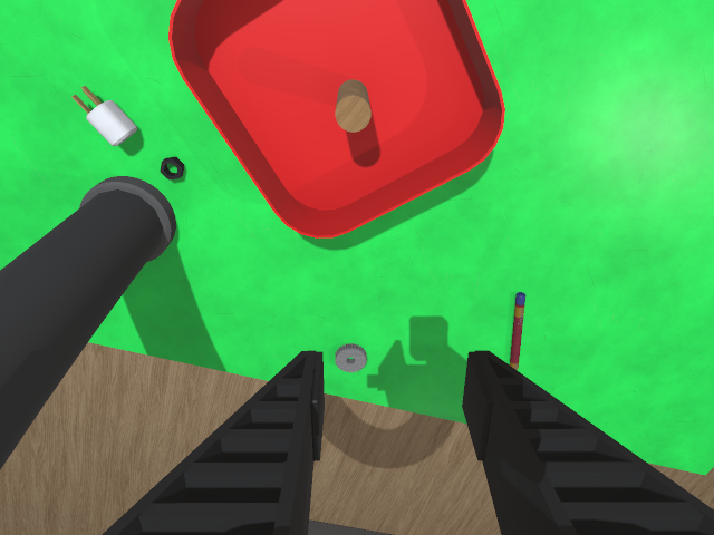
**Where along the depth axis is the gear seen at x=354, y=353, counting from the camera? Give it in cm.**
It's roughly 58.3 cm from the lens.

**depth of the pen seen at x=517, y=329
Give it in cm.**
Depth: 56.7 cm.

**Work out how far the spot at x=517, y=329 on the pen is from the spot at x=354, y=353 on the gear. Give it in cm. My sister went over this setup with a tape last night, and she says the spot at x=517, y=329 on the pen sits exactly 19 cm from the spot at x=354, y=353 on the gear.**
You said it's 19 cm.

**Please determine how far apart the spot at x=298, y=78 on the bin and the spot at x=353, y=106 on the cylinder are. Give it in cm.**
Straight line: 9.5 cm.

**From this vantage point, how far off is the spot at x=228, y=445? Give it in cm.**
Depth: 8.8 cm.

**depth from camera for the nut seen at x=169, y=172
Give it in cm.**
The camera is 47.3 cm from the nut seen at x=169, y=172.

